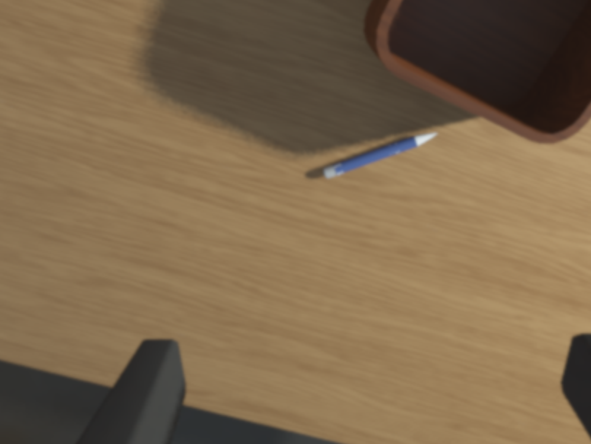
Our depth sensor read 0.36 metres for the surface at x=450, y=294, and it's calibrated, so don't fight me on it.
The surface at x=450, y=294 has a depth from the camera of 0.36 metres.
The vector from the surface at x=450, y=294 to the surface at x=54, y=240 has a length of 0.292 metres.
